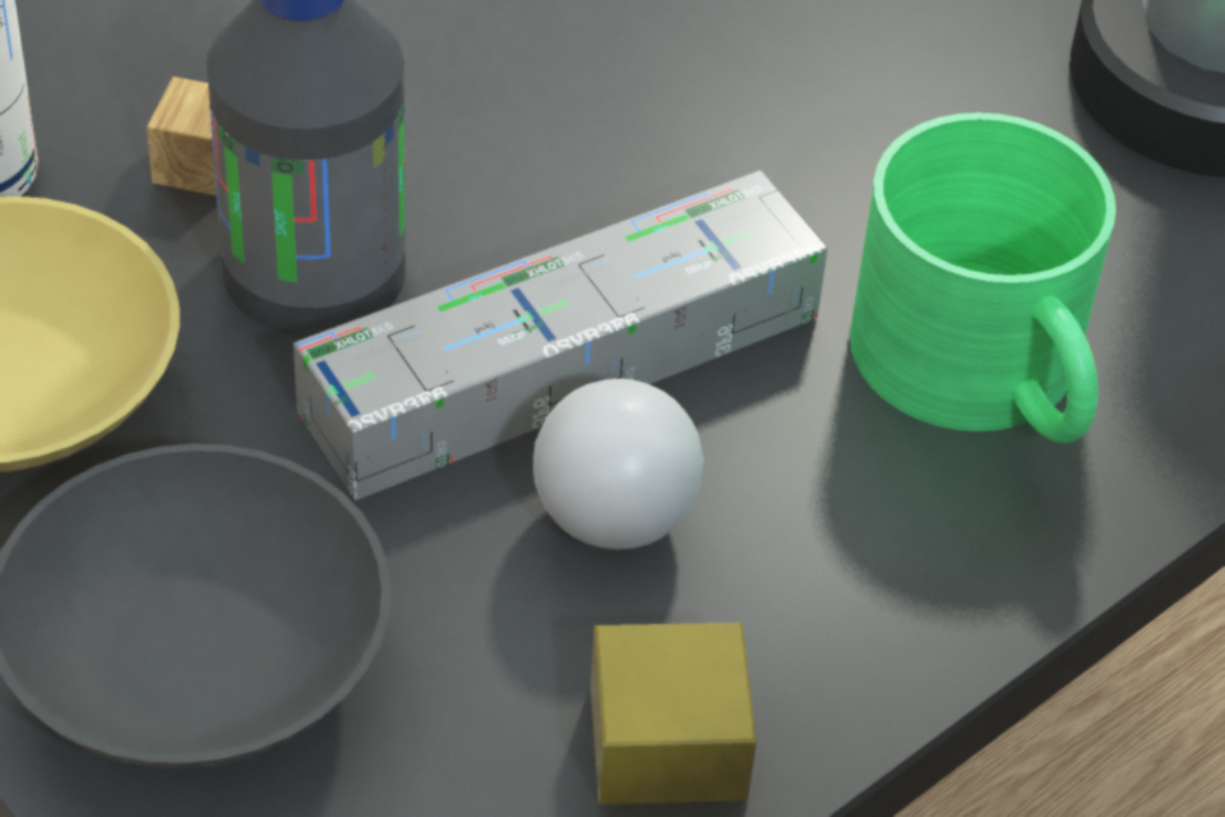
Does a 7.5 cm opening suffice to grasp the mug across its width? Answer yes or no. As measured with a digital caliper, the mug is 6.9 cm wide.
Yes

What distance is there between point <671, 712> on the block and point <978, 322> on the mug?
15.7 cm

